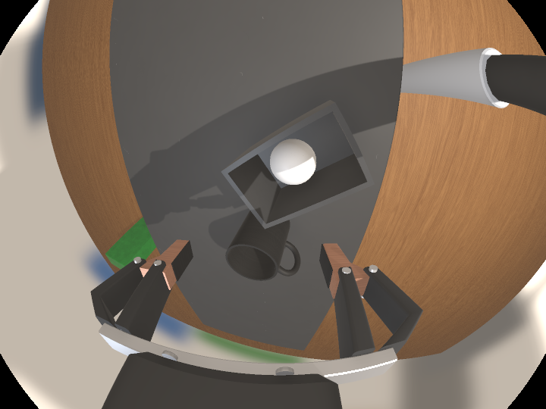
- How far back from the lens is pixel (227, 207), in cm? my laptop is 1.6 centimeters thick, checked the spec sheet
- Around 33.6 centimeters.
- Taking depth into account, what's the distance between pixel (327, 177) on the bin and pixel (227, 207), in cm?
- Around 18.7 centimeters.
